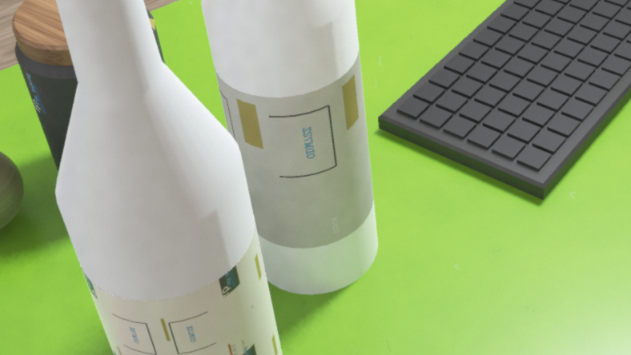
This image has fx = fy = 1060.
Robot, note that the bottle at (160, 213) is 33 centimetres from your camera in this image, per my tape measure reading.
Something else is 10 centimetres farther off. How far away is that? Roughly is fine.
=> 43 centimetres
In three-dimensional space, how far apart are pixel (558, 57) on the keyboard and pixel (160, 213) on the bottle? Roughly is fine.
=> 33 centimetres
